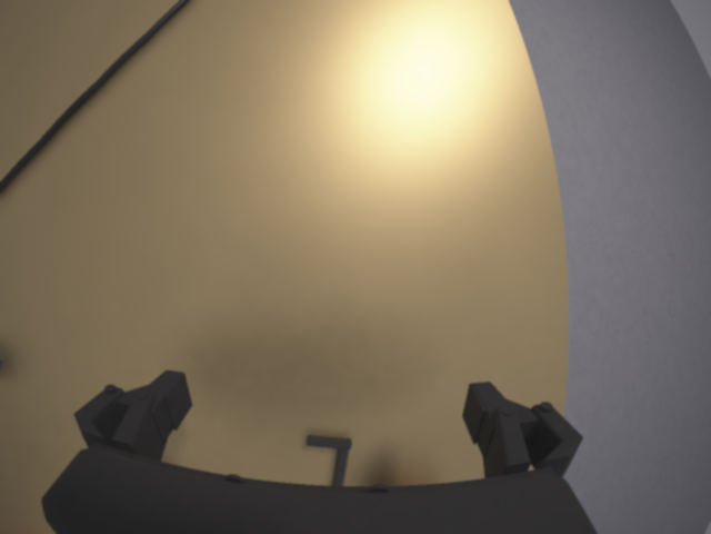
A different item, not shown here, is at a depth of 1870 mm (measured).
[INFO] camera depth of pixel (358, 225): 167 mm
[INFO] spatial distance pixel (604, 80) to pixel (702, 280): 1536 mm
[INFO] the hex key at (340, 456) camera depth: 152 mm
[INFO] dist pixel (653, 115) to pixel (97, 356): 2763 mm
